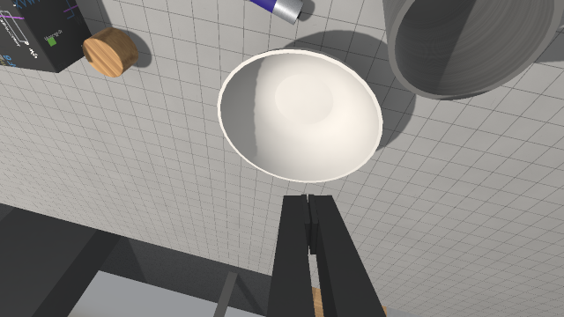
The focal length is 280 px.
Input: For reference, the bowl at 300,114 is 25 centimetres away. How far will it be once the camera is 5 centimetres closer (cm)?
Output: 20
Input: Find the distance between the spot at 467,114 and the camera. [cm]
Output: 21.9
